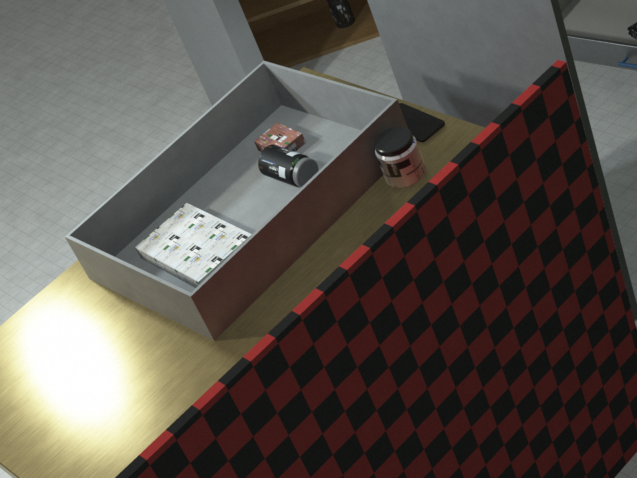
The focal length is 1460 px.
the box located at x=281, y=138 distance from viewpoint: 3.1 meters
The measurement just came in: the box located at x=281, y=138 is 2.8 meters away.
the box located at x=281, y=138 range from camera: 2.8 meters
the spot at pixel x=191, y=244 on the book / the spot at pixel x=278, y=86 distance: 0.4 meters
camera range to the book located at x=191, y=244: 2.6 meters
